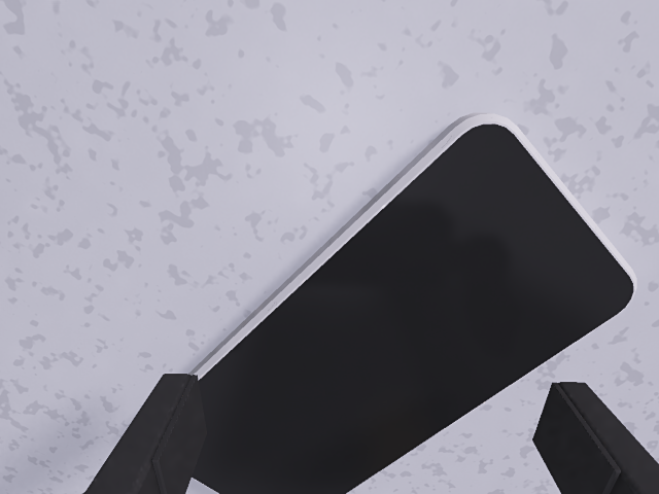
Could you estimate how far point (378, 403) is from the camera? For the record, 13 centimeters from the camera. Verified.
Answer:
13 centimeters.
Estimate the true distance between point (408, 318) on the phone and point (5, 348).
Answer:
14 centimeters.
